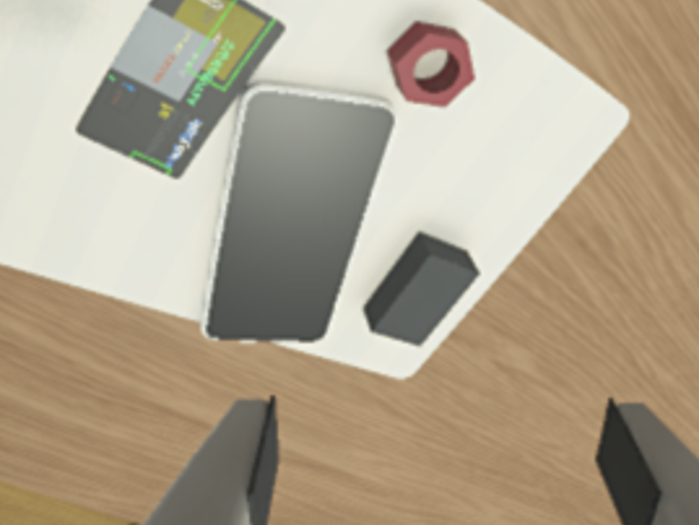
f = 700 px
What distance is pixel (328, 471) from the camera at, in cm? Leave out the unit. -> 48
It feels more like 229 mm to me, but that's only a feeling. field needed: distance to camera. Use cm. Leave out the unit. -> 48
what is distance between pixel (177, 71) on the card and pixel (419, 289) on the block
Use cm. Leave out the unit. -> 16.3
